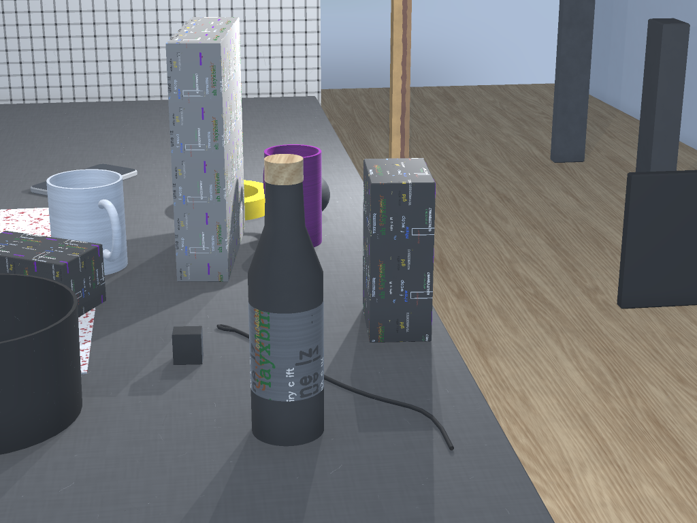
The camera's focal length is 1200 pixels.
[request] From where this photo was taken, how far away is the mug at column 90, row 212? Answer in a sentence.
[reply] Seen from the camera, the mug at column 90, row 212 lies at a depth of 1.317 meters.
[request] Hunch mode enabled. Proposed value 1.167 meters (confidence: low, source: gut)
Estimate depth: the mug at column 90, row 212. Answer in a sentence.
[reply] The mug at column 90, row 212 sits 1.317 meters from the camera.
